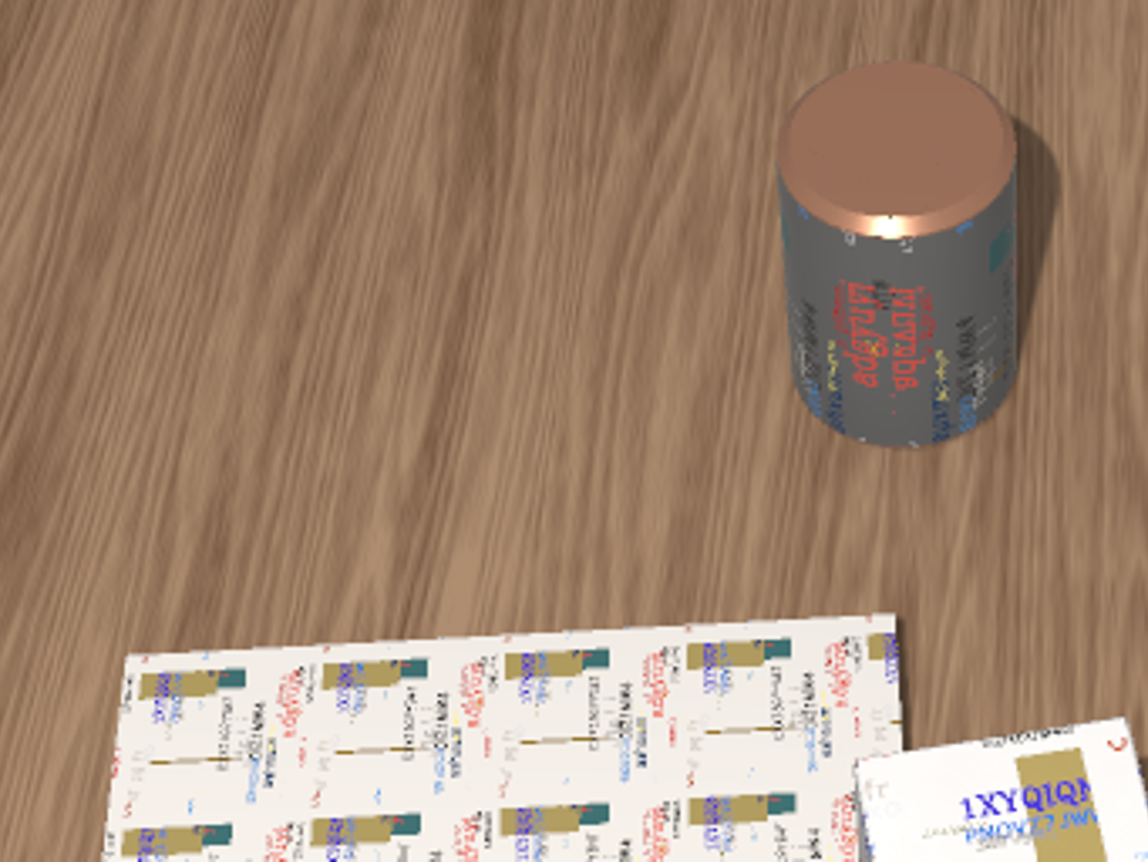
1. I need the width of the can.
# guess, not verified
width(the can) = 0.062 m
Around 0.071 m, I'd say.
